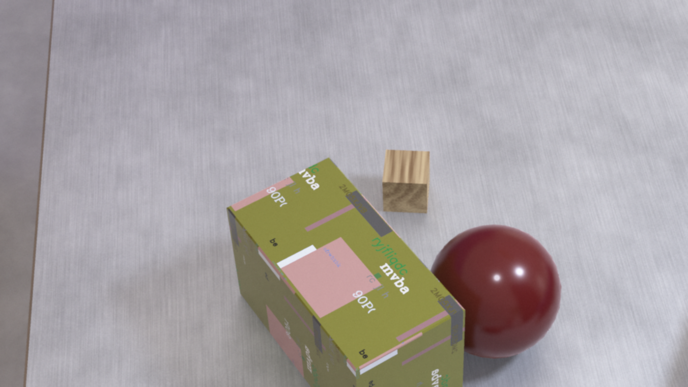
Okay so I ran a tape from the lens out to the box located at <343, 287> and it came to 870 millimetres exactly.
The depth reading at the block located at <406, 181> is 1010 millimetres.
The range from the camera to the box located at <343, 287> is 870 millimetres.
